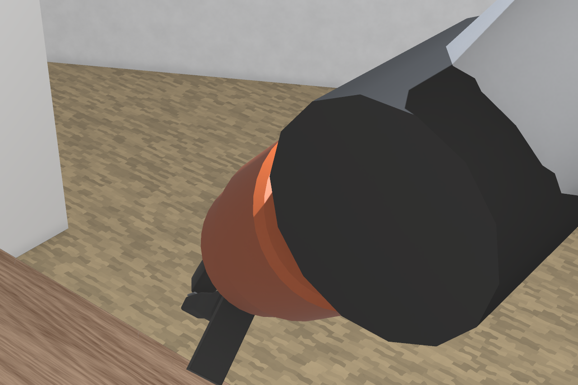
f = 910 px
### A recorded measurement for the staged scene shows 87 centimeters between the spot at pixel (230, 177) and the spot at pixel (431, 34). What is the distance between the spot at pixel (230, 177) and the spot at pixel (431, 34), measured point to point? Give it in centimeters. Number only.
87

